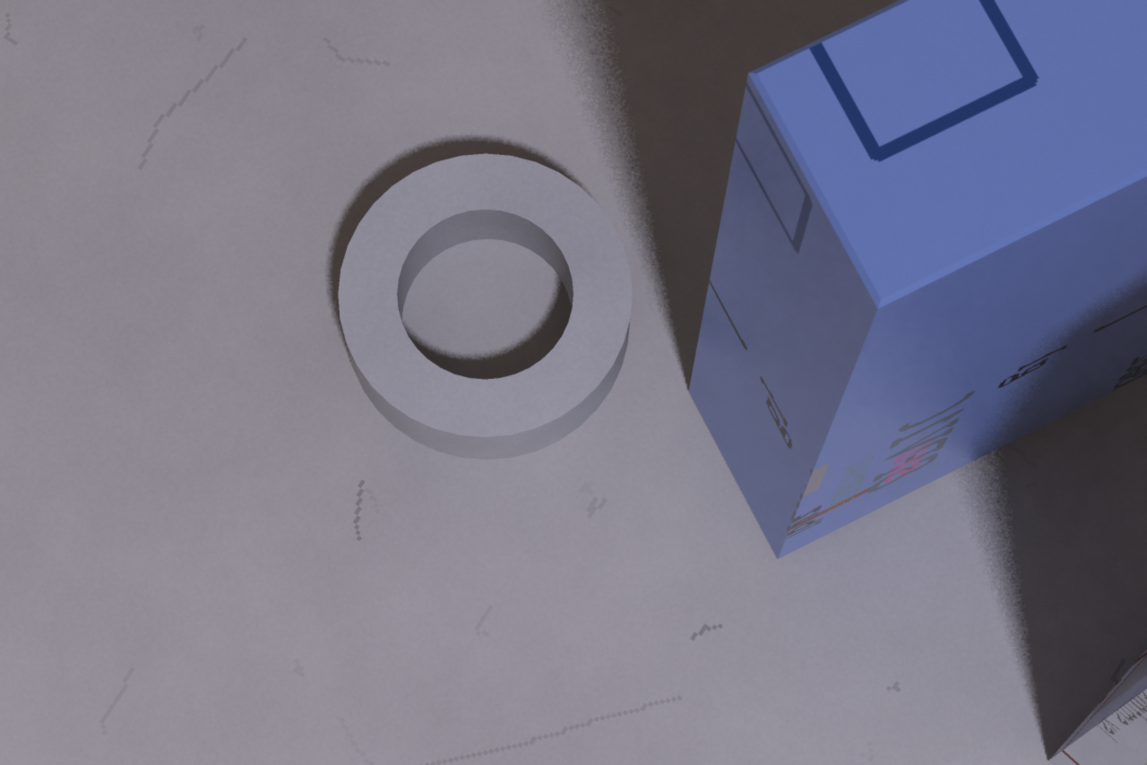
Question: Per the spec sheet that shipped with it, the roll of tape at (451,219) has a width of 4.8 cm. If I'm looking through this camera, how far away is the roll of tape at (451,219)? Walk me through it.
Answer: Physical span = 4.8 cm (as stated)
Endpoints: (347, 342), (629, 269)
Apparent span = √((629 − 347)² + (342 − 269)²) = 291 px
Focal length ≈ 3020 px
Distance = focal length × physical span / apparent span = 3020 × 4.8 / 291 = 49.8 cm
